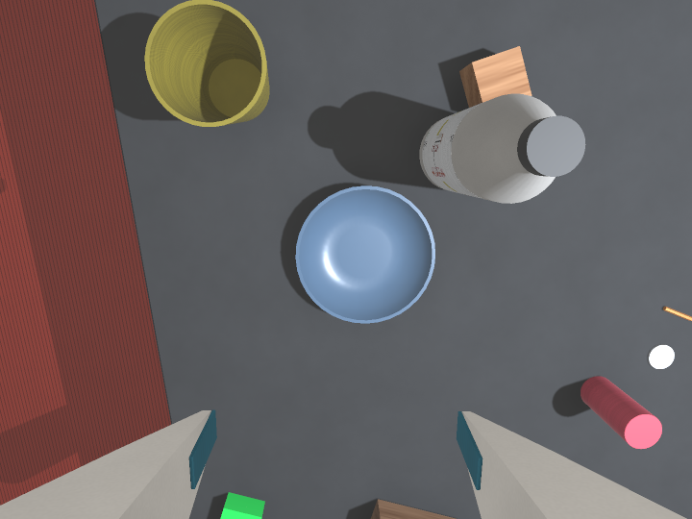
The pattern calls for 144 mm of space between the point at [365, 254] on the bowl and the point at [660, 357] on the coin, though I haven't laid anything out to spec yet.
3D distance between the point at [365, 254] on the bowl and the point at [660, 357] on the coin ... 314 mm
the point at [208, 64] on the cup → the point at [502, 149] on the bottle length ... 262 mm
